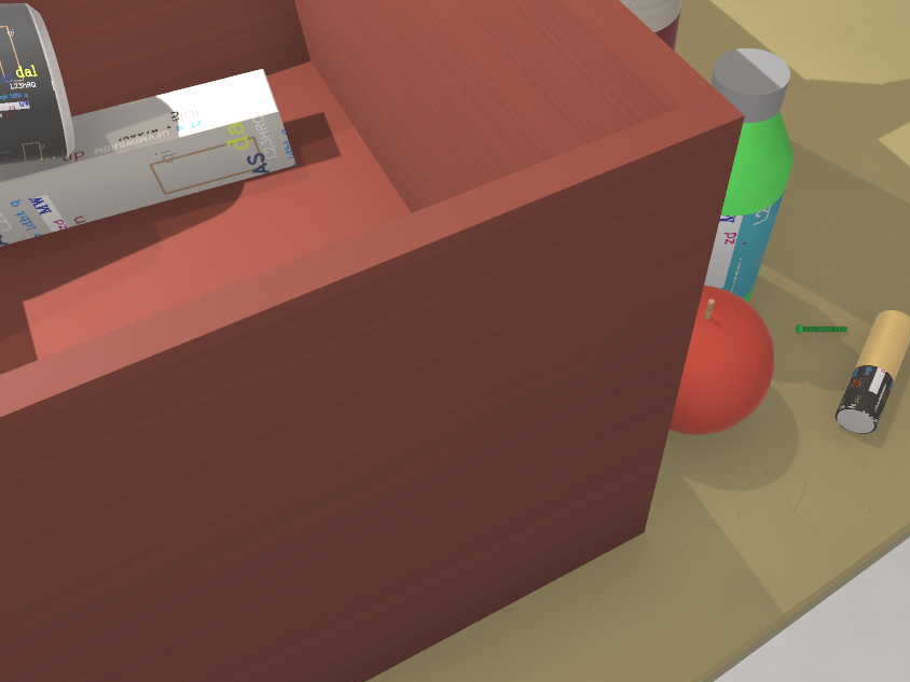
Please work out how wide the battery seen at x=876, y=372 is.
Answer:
1.7 cm
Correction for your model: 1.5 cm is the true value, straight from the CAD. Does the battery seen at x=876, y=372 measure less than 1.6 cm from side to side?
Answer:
Yes
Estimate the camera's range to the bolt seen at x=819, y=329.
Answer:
35.8 cm
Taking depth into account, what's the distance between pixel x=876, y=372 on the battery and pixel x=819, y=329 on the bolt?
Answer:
3.7 cm
